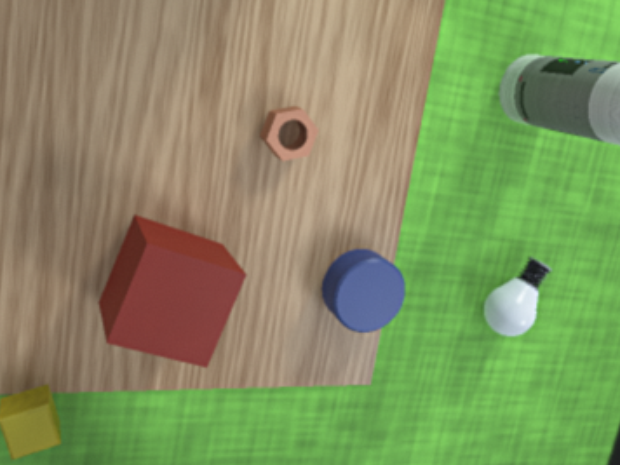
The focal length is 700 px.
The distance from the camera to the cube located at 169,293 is 33 cm.
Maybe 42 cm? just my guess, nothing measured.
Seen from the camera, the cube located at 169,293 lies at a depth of 33 cm.
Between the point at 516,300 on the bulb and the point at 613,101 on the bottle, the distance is 15 cm.
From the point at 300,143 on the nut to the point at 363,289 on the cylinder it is 9 cm.
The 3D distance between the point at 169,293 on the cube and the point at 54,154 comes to 9 cm.
